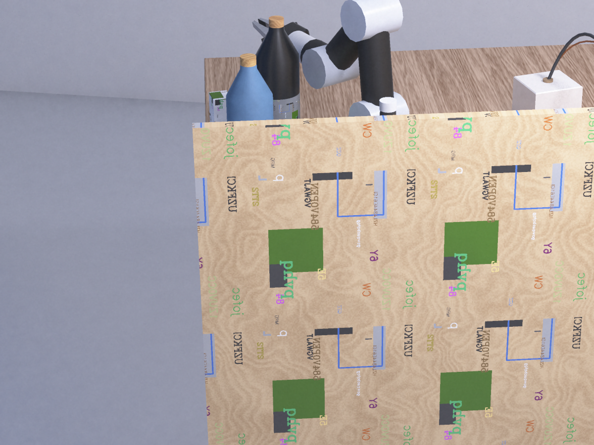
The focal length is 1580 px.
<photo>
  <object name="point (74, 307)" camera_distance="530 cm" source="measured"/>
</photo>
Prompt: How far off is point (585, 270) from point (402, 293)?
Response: 37 cm

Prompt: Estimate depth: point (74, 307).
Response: 530 cm

